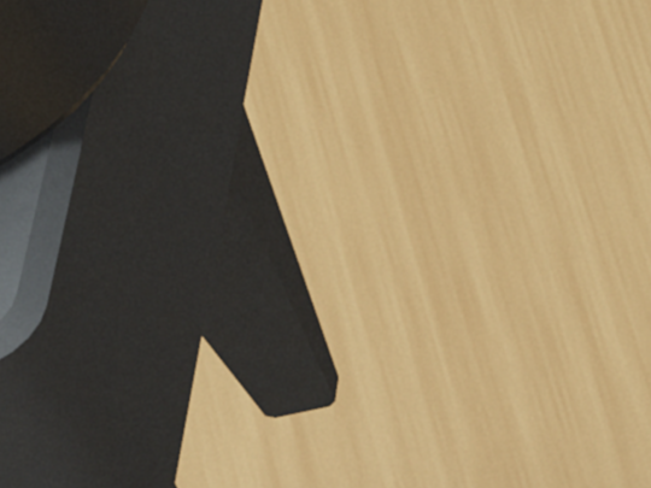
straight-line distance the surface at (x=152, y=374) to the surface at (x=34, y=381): 3 centimeters
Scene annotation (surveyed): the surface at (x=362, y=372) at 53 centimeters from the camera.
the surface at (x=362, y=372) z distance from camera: 53 centimeters
